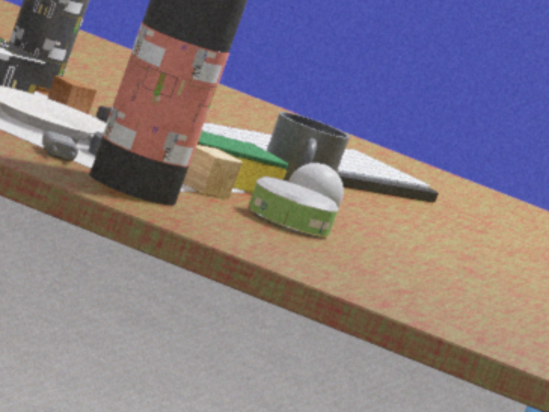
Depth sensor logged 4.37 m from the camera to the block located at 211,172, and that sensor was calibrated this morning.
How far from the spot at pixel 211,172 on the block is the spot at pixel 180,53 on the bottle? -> 0.21 m
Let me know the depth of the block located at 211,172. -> 4.37 m
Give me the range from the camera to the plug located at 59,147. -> 4.28 m
